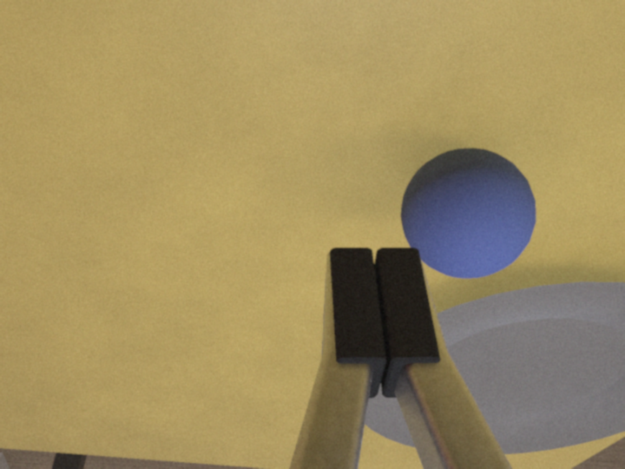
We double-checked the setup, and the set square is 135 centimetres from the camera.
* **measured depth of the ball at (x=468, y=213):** 22 centimetres
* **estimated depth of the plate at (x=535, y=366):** 40 centimetres
